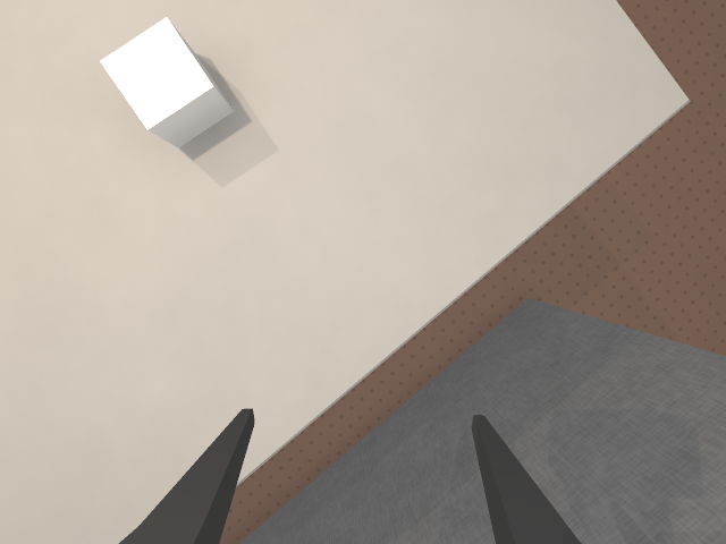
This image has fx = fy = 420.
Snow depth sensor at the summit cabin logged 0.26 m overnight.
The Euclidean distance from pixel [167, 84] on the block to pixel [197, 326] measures 0.141 m.
